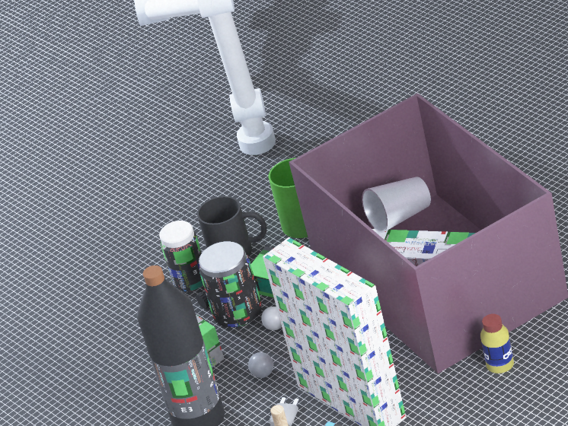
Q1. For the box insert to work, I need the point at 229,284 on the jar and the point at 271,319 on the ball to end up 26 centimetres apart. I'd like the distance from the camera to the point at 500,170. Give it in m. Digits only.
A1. 3.55

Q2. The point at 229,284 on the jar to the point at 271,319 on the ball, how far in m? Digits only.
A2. 0.09

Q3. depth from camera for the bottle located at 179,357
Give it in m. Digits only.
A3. 3.39

